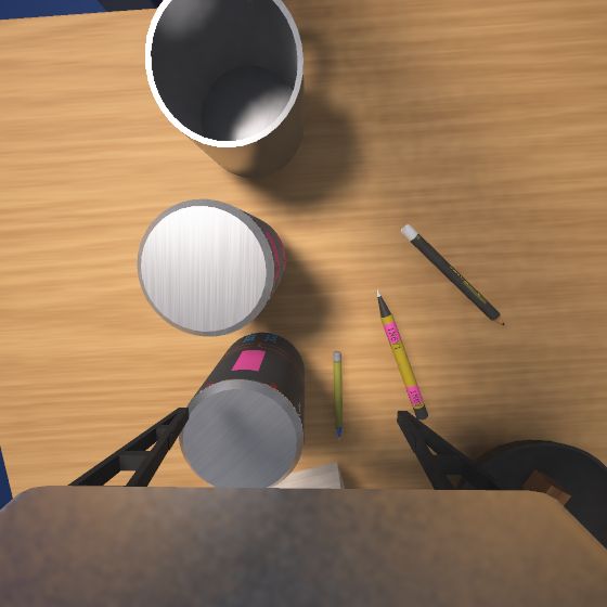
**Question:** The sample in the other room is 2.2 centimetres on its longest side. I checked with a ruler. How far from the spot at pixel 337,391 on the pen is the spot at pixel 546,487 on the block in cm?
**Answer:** 19.9

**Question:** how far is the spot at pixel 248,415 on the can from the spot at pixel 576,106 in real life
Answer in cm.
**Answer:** 33.3

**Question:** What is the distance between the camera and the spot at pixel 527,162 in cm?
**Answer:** 27

